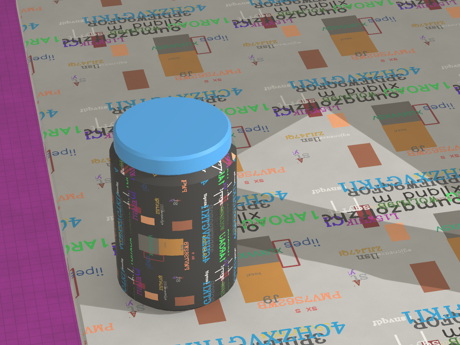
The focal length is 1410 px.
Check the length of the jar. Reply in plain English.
Around 152 millimetres, longest side.

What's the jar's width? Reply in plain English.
About 87 millimetres across.

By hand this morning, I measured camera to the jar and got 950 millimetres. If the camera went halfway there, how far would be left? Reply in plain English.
That comes to 475 millimetres.

